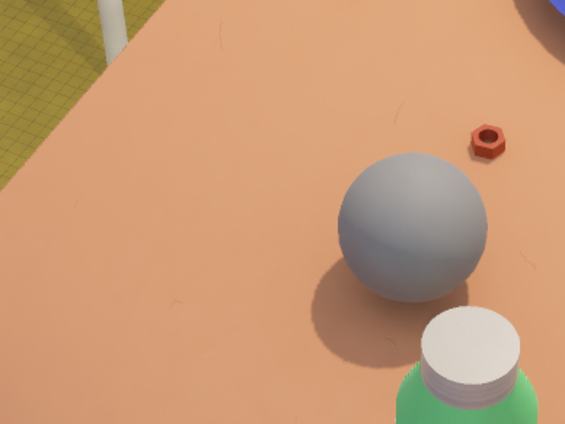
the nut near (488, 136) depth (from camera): 72.9 cm
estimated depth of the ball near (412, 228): 63.4 cm
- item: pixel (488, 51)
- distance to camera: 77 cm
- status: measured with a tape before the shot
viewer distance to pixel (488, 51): 77 cm
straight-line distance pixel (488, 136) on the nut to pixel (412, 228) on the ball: 11 cm
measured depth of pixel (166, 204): 71.6 cm
